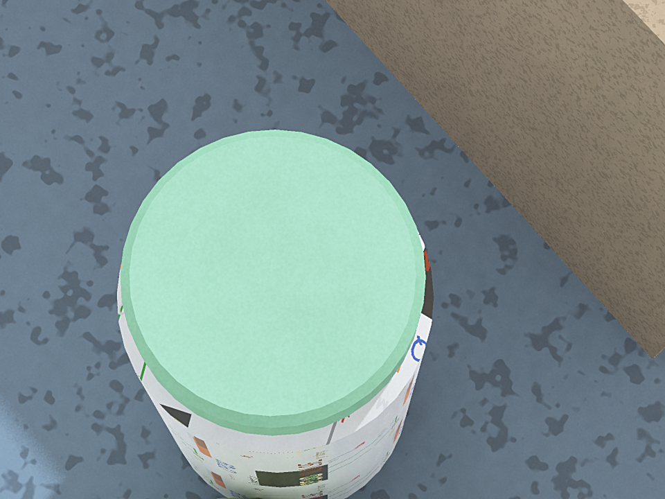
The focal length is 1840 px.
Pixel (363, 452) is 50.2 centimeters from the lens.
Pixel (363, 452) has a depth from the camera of 50.2 centimeters.
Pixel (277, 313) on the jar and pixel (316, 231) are 2.2 centimeters apart.
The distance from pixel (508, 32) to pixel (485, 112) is 7.2 centimeters.
